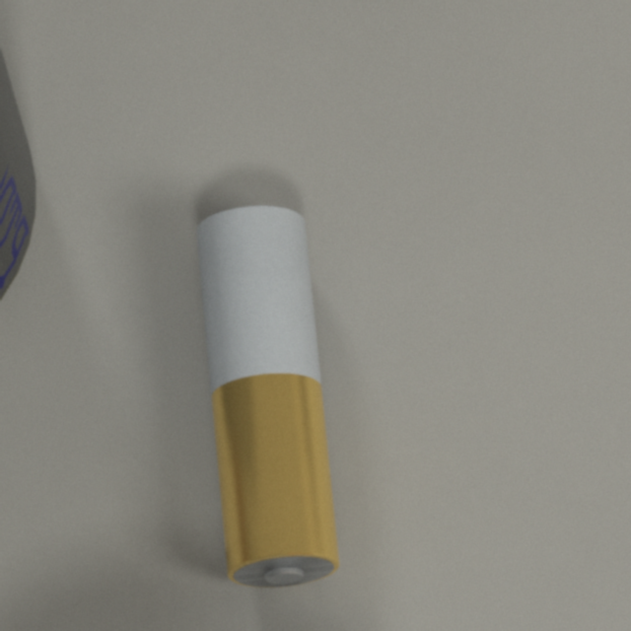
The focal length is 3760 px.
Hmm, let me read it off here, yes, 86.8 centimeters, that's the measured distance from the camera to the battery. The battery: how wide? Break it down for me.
Depth ≈ 86.8 cm (given)
Edges: (212, 401), (322, 390)
Size in pixels = √((322 − 212)² + (401 − 390)²) = 111 px
Actual size = depth × size in pixels ÷ focal length = 86.8 × 111 ÷ 3760 = 2.6 cm
